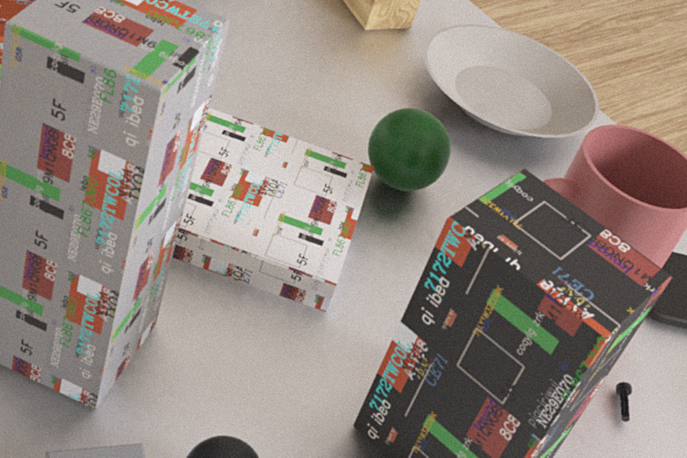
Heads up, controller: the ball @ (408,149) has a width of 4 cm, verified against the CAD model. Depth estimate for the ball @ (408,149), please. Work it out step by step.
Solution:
True size ≈ 4.0 cm (from the question)
Opposite edges: (368, 149), (450, 149)
Size in pixels = 450 - 368 = 82 px
Focal length ≈ 1090 px
Distance from the camera = focal length · true size / size in pixels = 1090 · 4.0 / 82 = 53.2 cm
